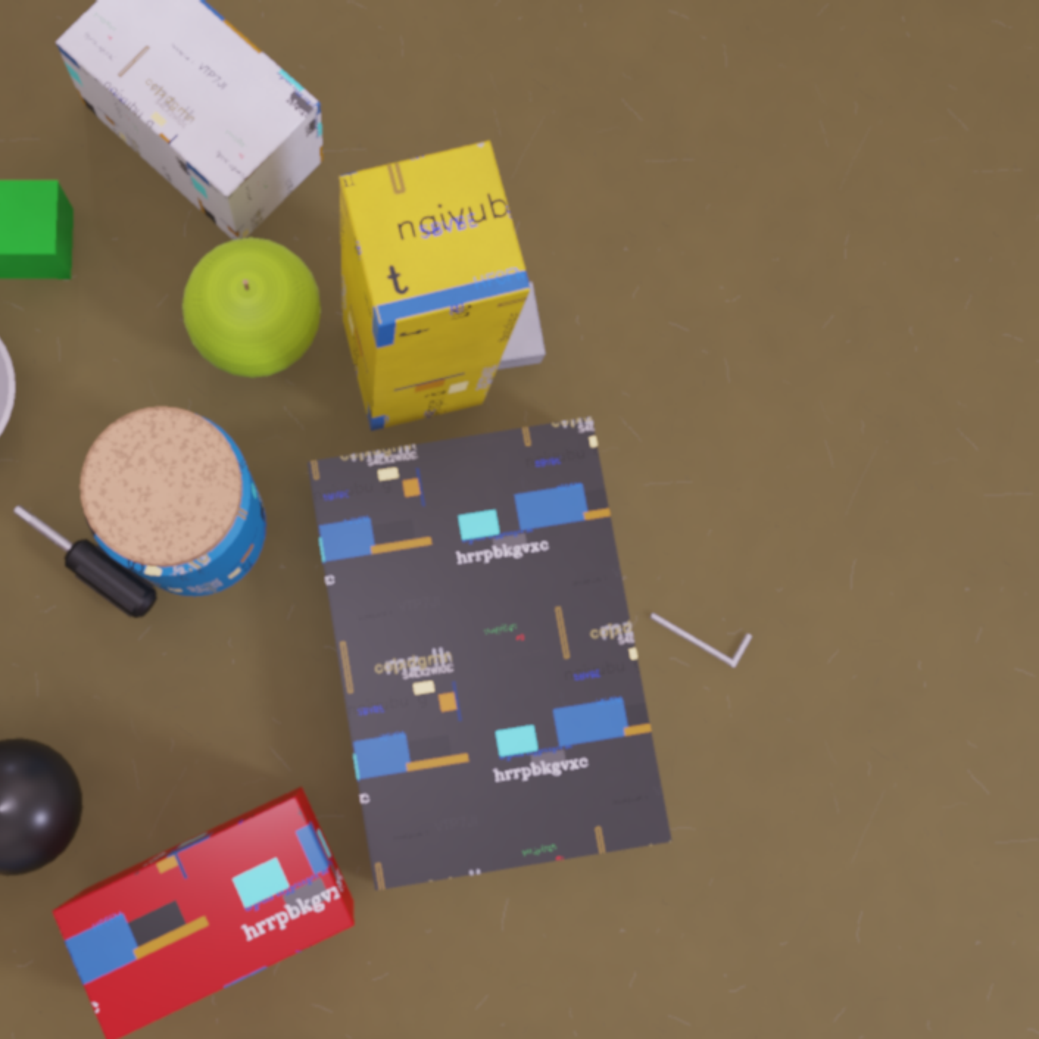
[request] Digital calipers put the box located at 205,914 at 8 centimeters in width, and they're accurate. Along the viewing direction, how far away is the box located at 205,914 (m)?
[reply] 0.718 m
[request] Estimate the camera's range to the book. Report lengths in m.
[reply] 0.793 m
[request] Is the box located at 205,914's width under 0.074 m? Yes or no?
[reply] no
